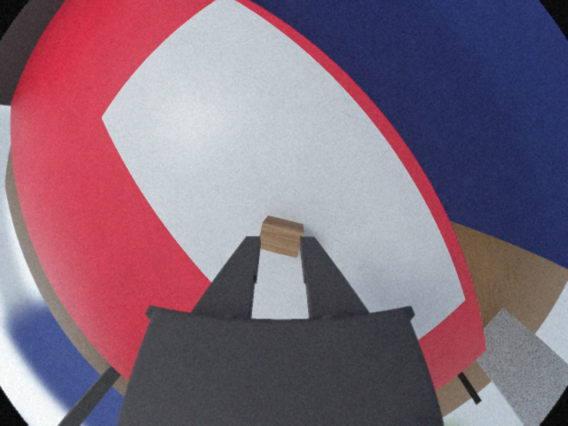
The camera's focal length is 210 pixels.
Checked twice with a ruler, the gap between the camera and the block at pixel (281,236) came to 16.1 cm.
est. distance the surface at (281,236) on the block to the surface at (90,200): 28.9 cm
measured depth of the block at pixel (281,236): 16.1 cm
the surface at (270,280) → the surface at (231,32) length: 27.1 cm
